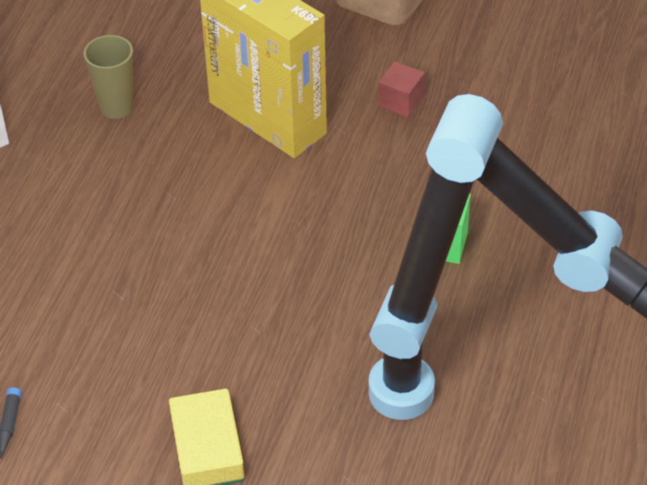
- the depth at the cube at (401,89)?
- Its depth is about 2.35 m.
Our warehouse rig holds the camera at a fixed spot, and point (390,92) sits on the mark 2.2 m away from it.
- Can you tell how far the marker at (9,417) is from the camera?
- The depth is 1.89 m.
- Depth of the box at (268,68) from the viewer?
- The depth is 2.09 m.
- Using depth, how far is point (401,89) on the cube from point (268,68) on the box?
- Straight line: 0.2 m.
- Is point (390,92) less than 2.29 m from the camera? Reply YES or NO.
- YES
